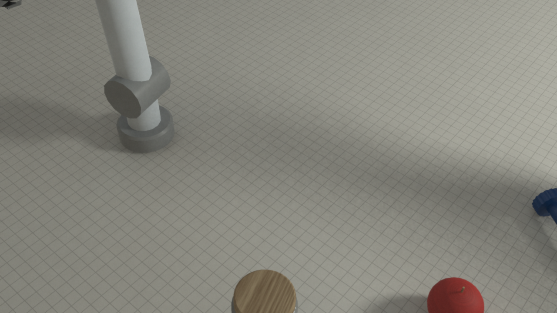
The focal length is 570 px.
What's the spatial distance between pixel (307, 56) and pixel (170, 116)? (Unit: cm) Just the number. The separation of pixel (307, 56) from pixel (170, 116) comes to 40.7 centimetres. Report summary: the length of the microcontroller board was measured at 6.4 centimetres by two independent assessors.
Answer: 40.7
